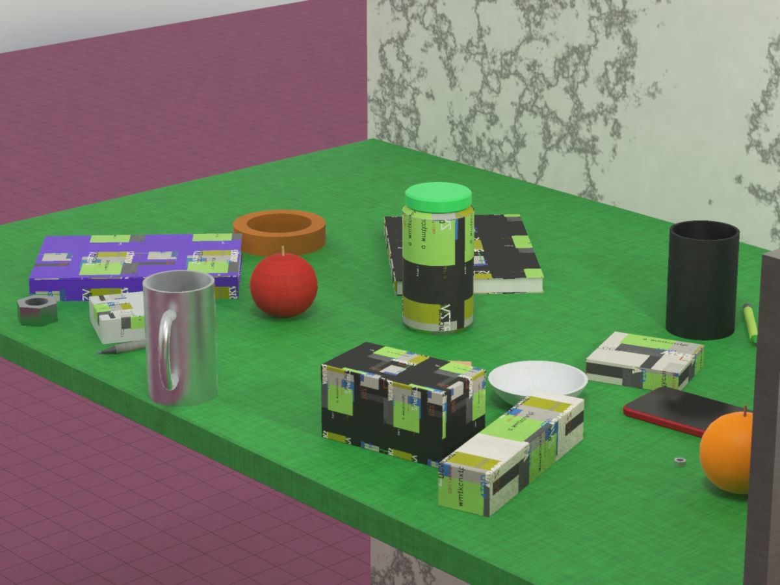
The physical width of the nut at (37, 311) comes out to 4 centimeters.
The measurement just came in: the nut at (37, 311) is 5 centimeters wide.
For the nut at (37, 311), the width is 5 centimeters.
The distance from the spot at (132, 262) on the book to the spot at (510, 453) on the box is 85 centimeters.
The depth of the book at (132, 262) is 286 centimeters.
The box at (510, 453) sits 220 centimeters from the camera.
